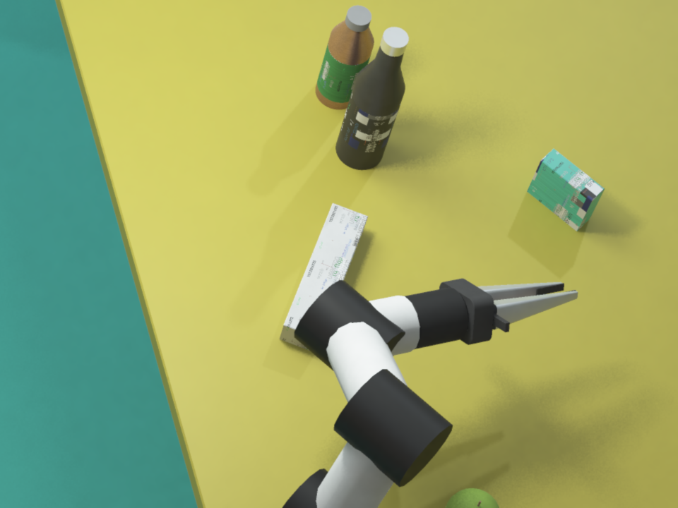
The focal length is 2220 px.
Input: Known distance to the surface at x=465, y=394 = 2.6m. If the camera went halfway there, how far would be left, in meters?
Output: 1.3m
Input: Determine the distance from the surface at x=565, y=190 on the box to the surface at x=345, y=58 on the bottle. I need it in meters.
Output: 0.31m
